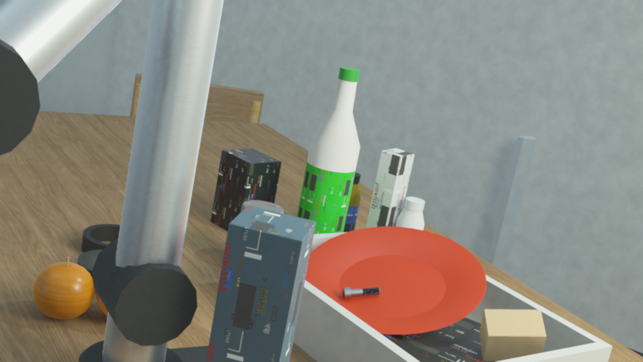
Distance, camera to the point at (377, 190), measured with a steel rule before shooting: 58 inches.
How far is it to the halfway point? 29 inches
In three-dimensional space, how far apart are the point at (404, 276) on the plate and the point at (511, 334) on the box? Approximately 8 inches
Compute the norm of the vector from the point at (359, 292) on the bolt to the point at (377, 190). Approximately 11.2 inches
